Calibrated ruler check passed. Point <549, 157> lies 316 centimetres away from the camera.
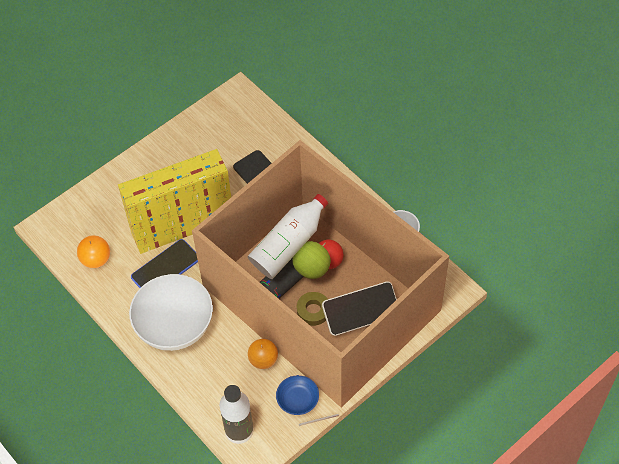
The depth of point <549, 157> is 316 centimetres.
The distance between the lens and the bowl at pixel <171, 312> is 225 centimetres.
